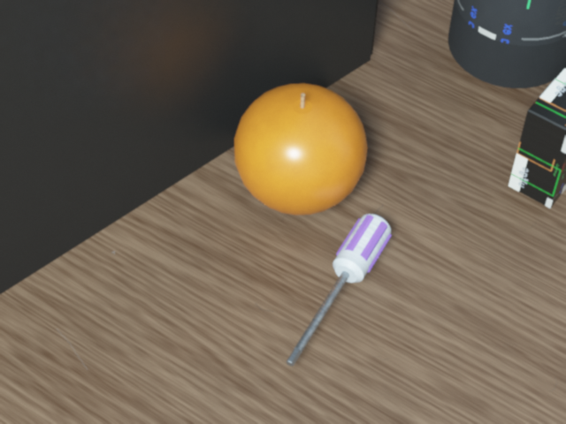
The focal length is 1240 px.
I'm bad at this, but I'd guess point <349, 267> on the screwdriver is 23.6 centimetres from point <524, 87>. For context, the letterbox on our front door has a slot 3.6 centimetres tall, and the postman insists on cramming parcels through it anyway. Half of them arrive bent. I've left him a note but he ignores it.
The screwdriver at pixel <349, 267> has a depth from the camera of 73.1 centimetres.
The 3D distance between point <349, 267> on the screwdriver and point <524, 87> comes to 21.1 centimetres.
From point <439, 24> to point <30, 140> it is 34.7 centimetres.
